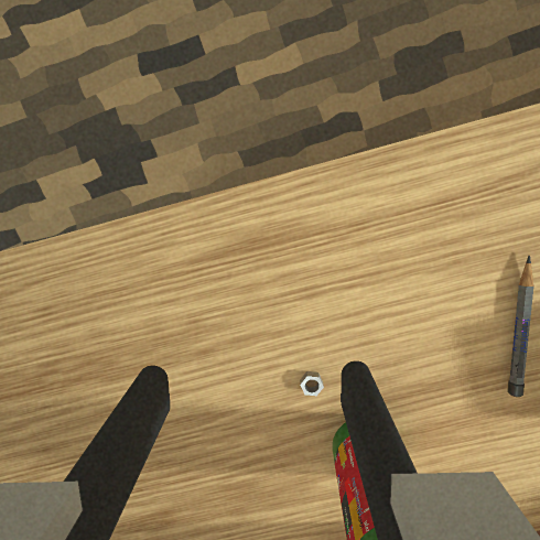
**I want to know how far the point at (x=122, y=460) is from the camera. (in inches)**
4 inches

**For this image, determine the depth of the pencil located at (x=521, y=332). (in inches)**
9.3 inches

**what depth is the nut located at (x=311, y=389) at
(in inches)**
10.1 inches

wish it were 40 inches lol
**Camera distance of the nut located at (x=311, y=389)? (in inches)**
10.1 inches

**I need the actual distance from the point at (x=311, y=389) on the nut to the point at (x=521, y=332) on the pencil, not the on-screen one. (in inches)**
5.2 inches

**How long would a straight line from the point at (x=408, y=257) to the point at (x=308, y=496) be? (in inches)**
7 inches

